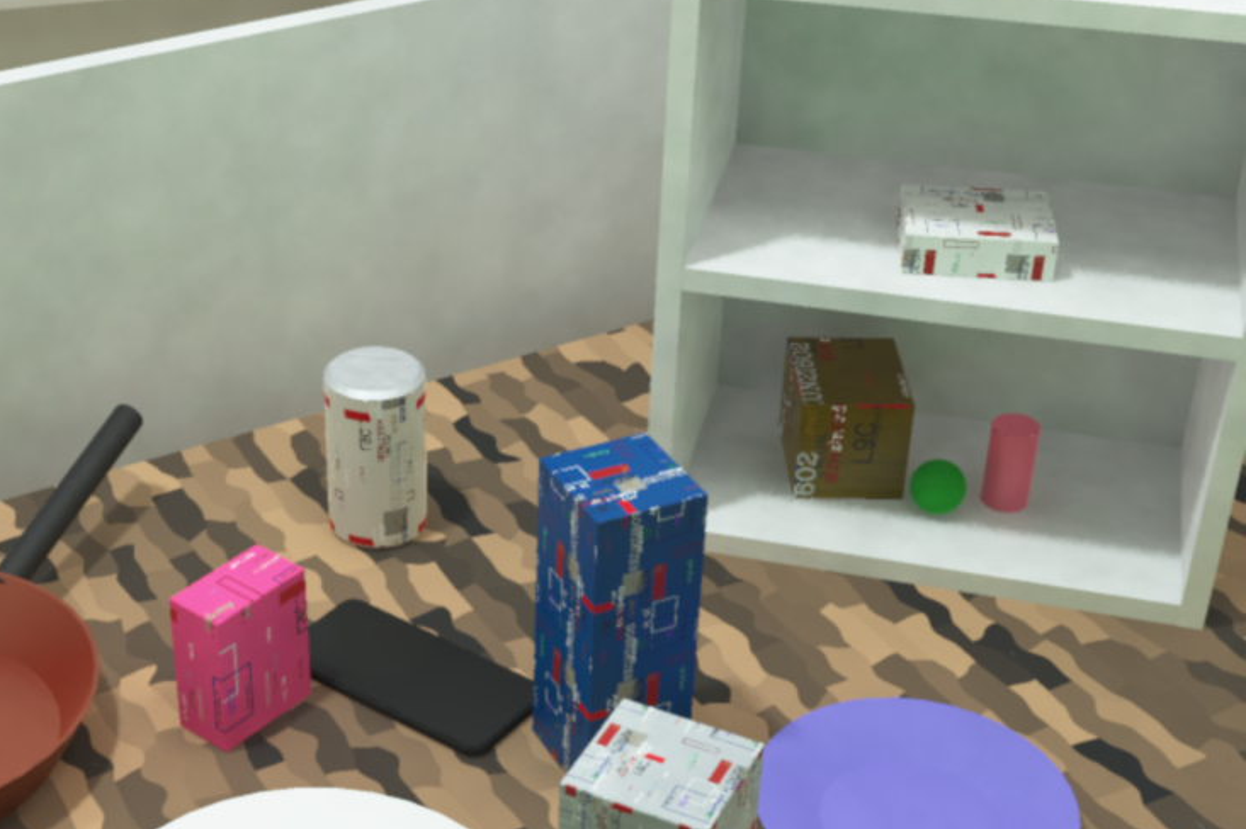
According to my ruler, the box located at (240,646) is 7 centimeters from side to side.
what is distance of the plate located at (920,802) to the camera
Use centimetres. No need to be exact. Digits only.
105

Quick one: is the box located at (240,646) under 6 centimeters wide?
No.

